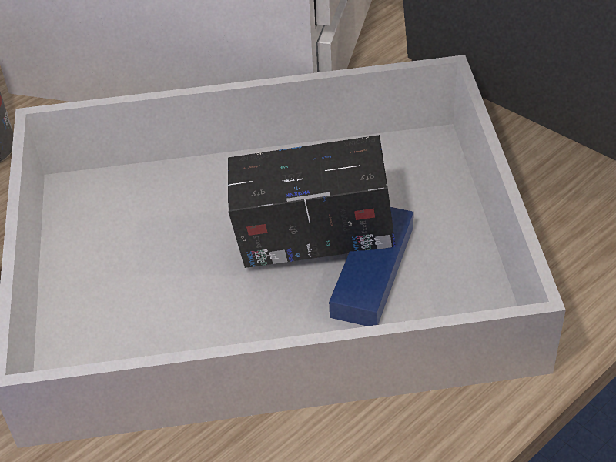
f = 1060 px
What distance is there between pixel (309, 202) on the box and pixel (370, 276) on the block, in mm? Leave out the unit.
80
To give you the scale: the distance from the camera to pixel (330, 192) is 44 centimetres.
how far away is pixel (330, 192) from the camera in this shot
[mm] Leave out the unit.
440
